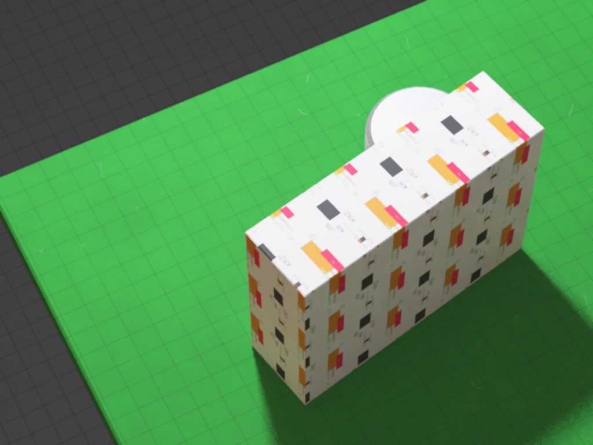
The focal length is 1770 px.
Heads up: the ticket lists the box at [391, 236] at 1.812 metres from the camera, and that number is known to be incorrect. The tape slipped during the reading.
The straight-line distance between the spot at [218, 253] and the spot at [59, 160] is 0.152 metres.
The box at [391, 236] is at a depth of 1.165 metres.
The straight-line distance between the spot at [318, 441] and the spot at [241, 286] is 0.139 metres.
